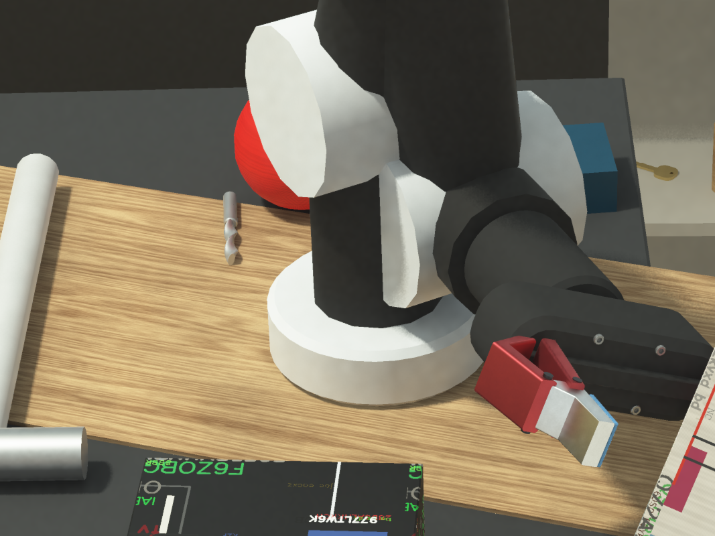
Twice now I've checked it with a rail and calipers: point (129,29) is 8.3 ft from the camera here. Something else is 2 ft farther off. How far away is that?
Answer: Going by the figure you gave, it's 10.3 ft.
